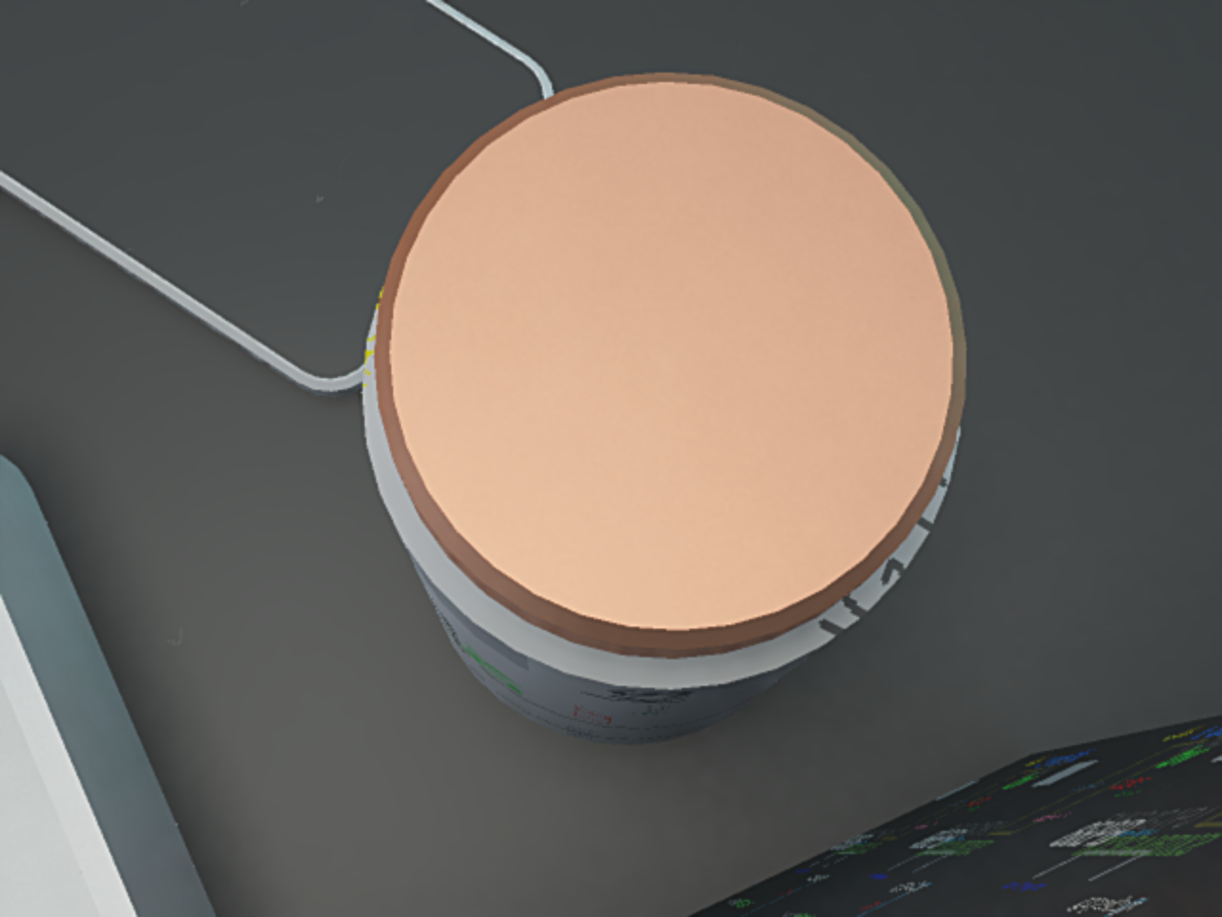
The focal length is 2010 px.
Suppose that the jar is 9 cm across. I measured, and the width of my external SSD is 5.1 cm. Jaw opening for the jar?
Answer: 9 cm
